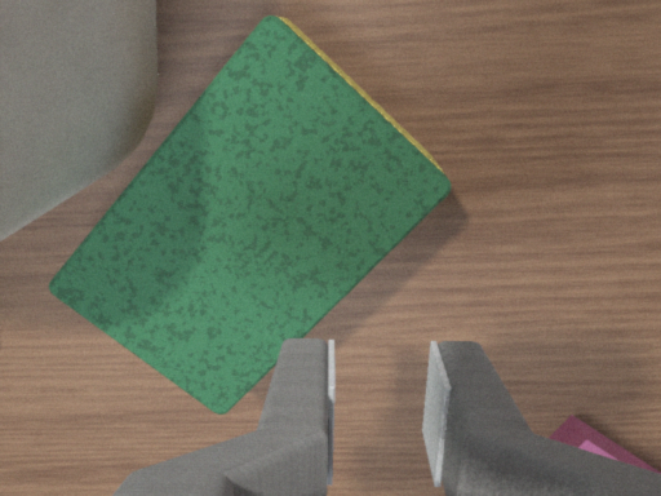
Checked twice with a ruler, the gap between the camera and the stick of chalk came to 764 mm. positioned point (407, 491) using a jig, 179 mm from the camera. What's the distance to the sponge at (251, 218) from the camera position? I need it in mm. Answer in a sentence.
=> The depth is 122 mm.
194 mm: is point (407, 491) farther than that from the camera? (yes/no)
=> no
